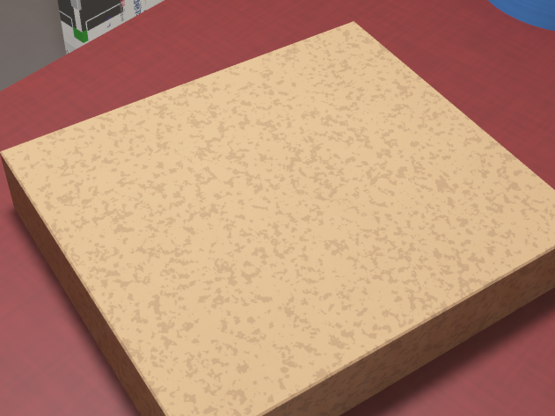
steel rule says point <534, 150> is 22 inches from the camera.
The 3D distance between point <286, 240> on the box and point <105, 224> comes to 4 inches.
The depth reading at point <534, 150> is 22 inches.
